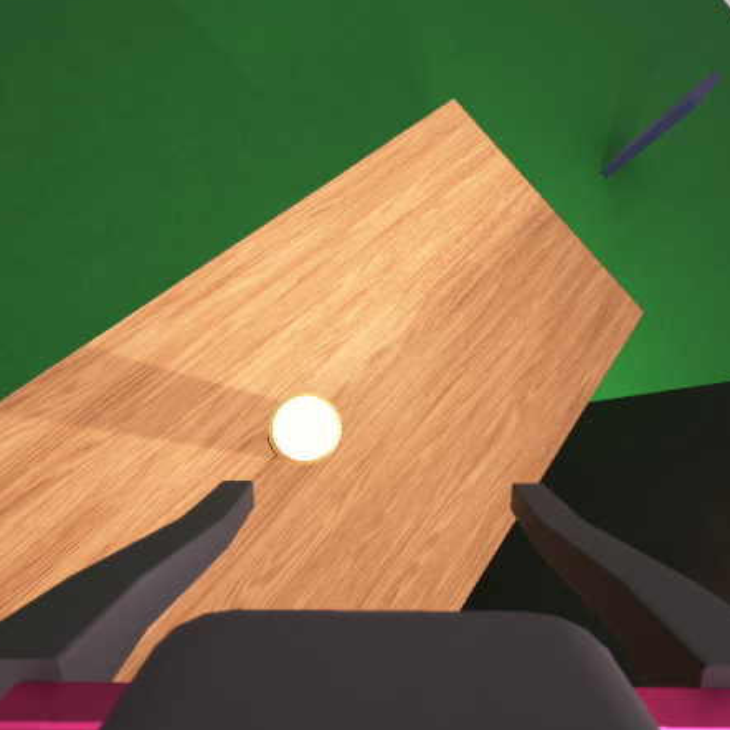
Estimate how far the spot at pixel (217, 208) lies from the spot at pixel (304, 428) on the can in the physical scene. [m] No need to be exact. 1.07 m
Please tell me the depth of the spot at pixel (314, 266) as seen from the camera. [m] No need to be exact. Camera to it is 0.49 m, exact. The answer is 0.49 m.
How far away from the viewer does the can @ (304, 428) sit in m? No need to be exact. The camera is 0.32 m from the can @ (304, 428).
